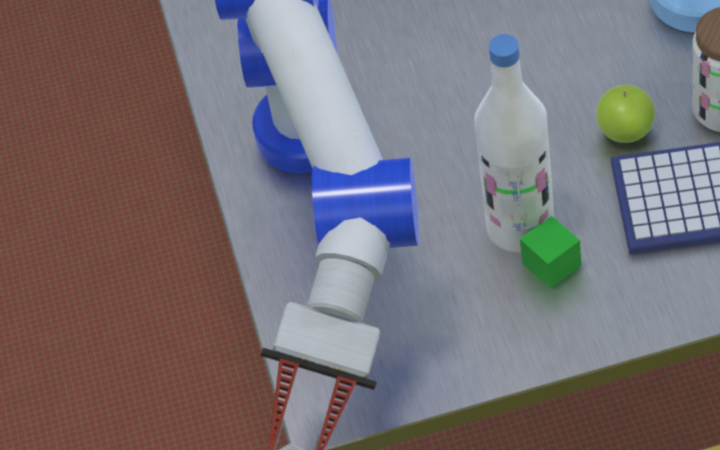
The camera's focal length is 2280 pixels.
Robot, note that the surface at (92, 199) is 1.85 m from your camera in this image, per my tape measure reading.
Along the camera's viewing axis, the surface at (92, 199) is 1.85 m out.
